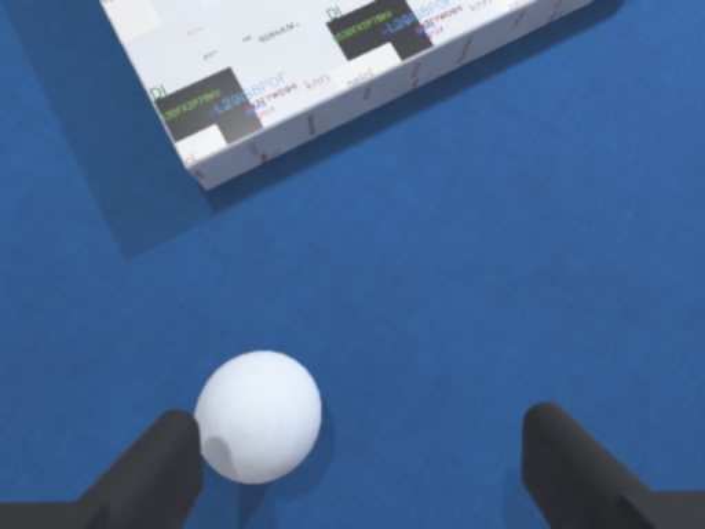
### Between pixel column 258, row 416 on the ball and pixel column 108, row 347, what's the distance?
~7.7 cm

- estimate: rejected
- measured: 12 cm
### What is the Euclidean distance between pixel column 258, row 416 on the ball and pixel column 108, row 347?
12 cm

